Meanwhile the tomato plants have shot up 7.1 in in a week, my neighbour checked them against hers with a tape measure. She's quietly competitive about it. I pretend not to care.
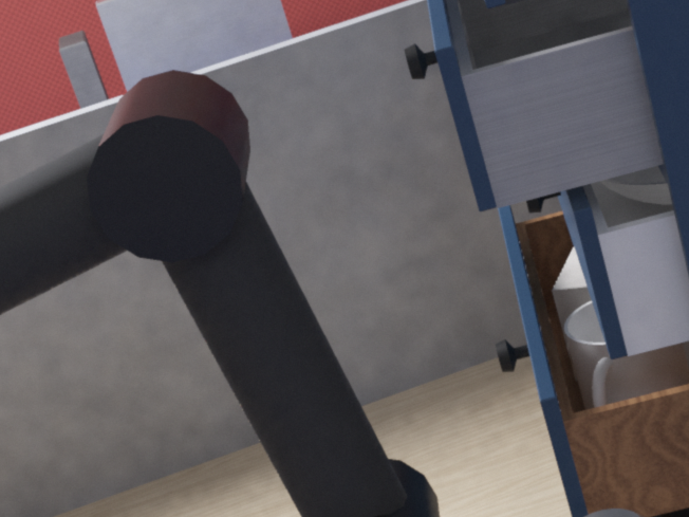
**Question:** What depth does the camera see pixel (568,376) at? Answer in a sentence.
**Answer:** The z-distance from the camera to pixel (568,376) is 52.3 in.

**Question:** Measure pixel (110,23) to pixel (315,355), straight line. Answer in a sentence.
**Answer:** The segment joining pixel (110,23) and pixel (315,355) has a length of 94.6 in.

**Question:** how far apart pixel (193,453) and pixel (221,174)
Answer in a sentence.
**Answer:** Measured point to point, pixel (193,453) and pixel (221,174) are 32.5 in apart.

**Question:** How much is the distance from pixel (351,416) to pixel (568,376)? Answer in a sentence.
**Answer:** Taking depth into account, pixel (351,416) and pixel (568,376) are 14.3 in apart.

